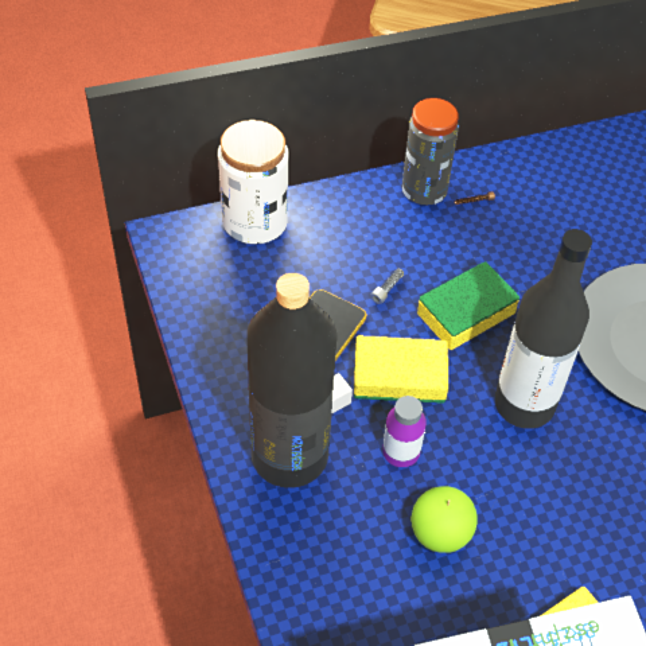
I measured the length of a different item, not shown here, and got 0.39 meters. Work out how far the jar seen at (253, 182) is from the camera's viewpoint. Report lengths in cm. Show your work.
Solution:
Actual size ~ 8.2 cm
Endpoints: (220, 182), (287, 182)
Size in pixels = 287 - 220 = 67 px
Focal length ~ 1140 px
Depth = focal length * actual size / size in pixels = 1140 * 8.2 / 67 = 139.5 cm
